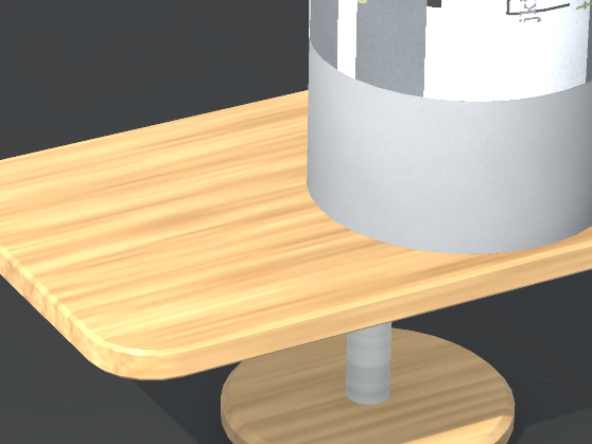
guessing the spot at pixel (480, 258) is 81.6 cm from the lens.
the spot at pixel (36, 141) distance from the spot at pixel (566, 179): 25.2 cm
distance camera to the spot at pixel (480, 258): 83.3 cm
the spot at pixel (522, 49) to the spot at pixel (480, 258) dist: 5.3 cm
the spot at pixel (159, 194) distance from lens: 86 cm
